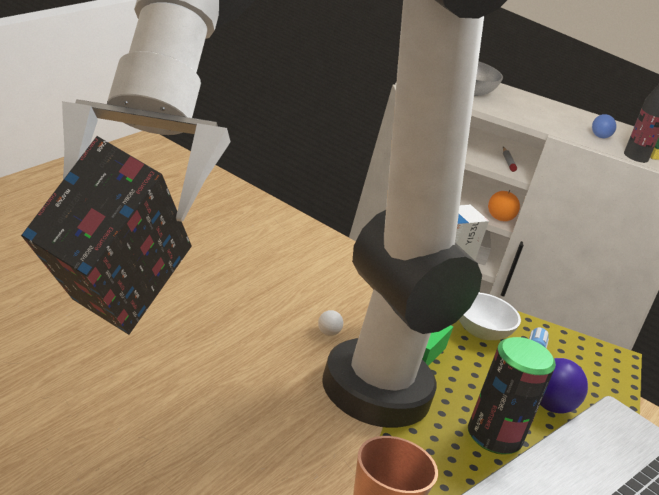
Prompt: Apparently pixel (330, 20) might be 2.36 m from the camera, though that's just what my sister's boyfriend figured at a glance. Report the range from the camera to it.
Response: 5.13 m

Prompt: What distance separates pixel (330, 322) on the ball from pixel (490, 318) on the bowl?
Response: 0.25 m

